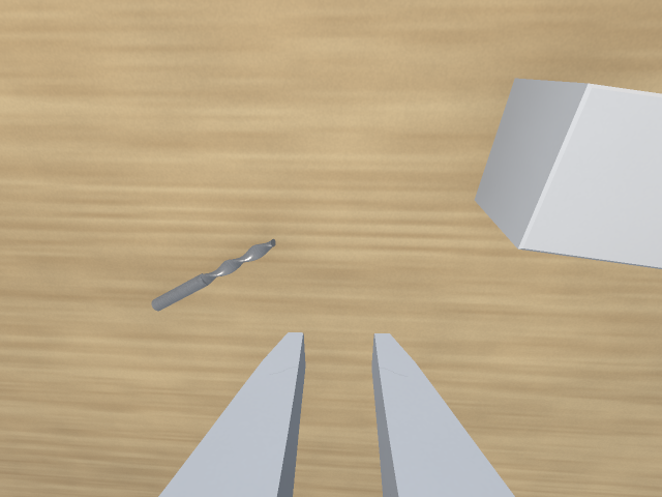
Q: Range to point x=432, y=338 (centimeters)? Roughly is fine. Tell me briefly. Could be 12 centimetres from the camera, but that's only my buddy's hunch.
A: 13 centimetres, roughly.
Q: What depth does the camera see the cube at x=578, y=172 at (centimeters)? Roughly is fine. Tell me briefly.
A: Roughly 7 centimetres from the viewpoint.
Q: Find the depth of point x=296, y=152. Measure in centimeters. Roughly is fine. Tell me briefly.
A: Somewhere near 11 centimetres.
